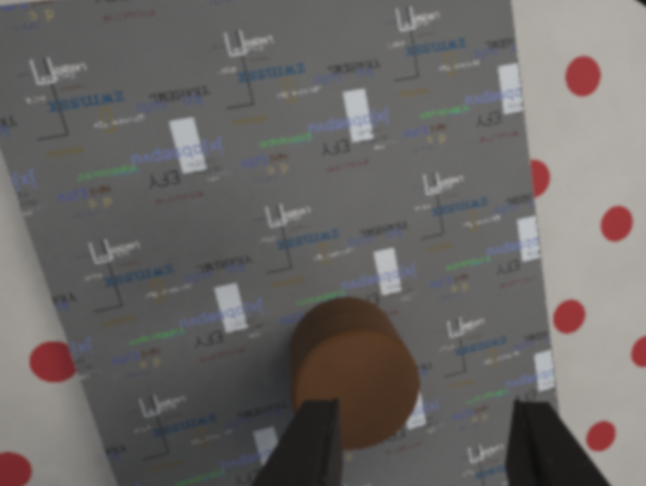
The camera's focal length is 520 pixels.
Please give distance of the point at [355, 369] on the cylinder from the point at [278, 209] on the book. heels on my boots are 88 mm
61 mm
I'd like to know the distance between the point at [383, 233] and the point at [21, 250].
119 mm
